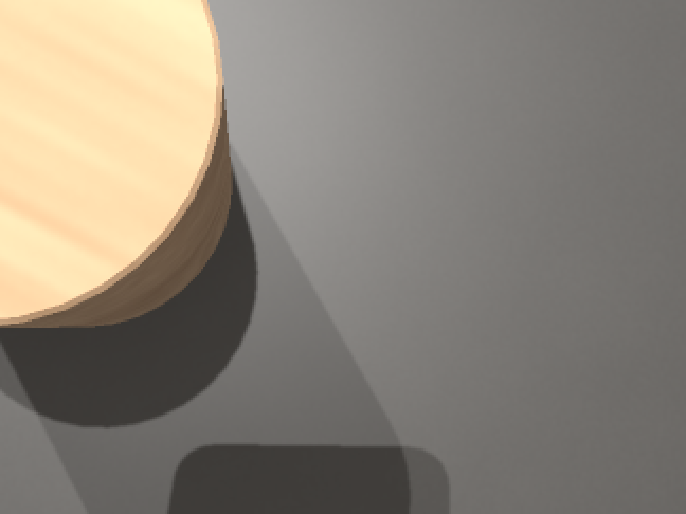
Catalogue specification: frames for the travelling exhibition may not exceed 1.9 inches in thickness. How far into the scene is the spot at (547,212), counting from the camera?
About 5.3 inches from the camera.
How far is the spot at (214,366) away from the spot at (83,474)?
My estimate is 0.8 inches.
